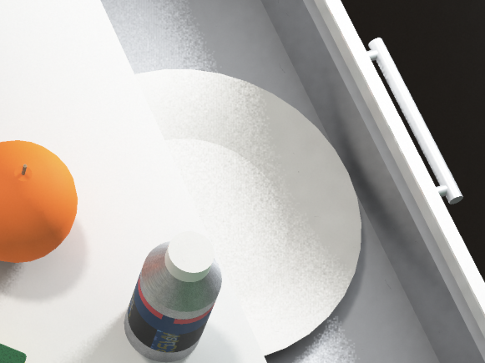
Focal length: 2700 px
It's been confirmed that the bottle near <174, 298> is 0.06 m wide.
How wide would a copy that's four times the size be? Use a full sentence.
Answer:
It works out to 0.24 m.
